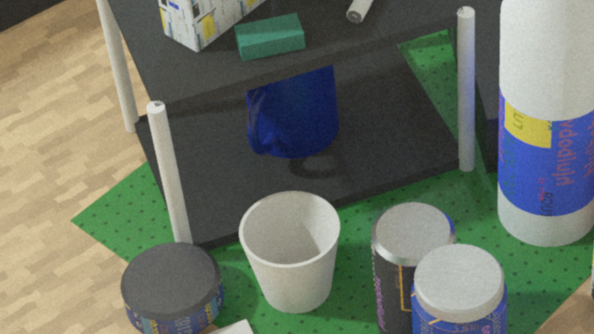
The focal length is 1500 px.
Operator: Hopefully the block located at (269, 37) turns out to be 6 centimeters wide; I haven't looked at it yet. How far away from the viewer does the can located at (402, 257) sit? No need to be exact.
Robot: 115 centimeters
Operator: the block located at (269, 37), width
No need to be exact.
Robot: 3 centimeters
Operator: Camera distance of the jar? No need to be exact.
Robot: 110 centimeters
